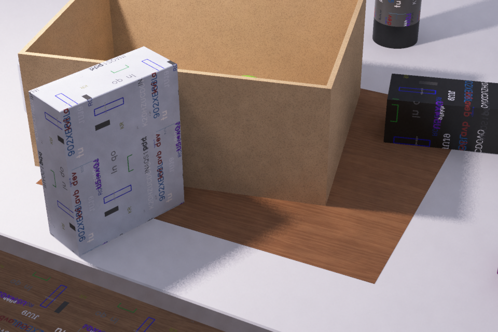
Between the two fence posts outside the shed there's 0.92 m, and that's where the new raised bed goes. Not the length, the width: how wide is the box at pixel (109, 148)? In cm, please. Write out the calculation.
Distance ≈ 114.8 cm
Opposite edges: (39, 162), (180, 141)
Apparent span = sqrt((180 - 39)^2 + (162 - 141)^2) = 143 px
Focal length ≈ 960 px
Real span = distance * apparent span / focal length = 114.8 * 143 / 960 = 17.1 cm
